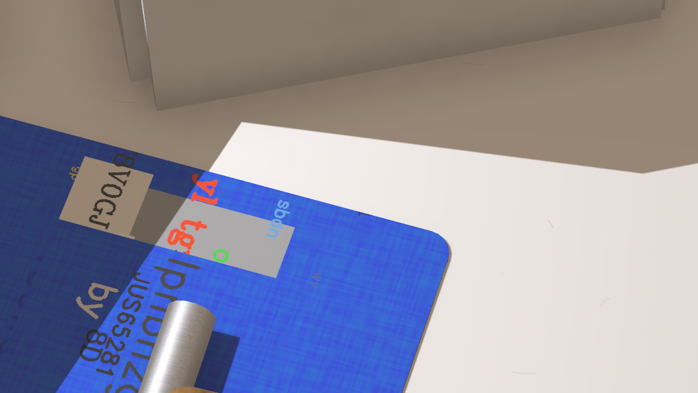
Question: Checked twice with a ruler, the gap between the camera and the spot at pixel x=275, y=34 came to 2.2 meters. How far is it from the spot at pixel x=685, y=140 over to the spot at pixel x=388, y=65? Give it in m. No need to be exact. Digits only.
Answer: 0.2

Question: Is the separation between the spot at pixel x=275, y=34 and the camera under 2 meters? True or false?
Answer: false

